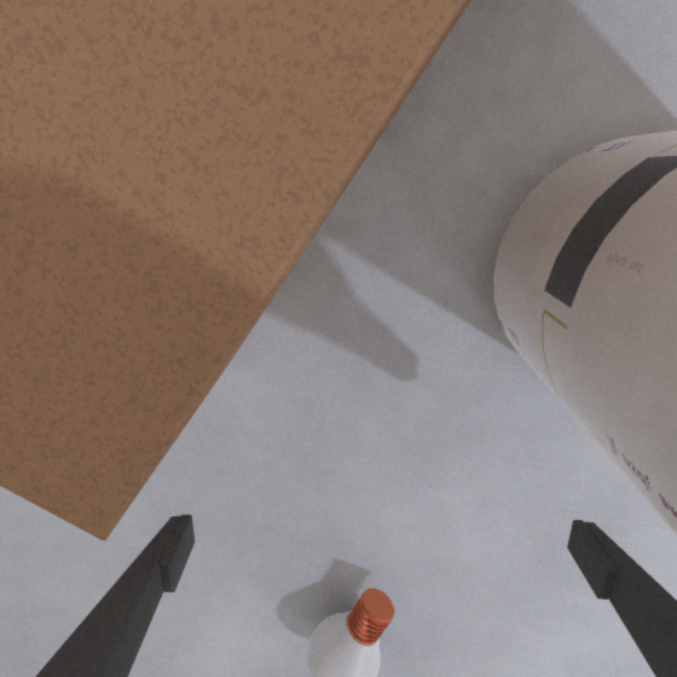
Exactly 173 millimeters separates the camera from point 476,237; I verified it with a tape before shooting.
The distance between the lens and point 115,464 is 95 millimeters.
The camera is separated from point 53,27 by 68 millimeters.
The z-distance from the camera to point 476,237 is 173 millimeters.
